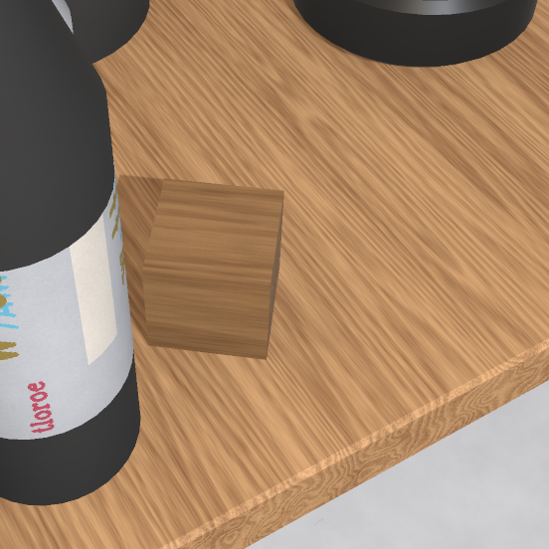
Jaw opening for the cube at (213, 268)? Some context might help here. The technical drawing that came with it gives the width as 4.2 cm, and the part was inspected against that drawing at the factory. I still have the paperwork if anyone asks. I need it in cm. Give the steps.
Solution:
Real span = 4.2 cm (as stated)
There's nothing to calculate: the width is 4.2 cm.
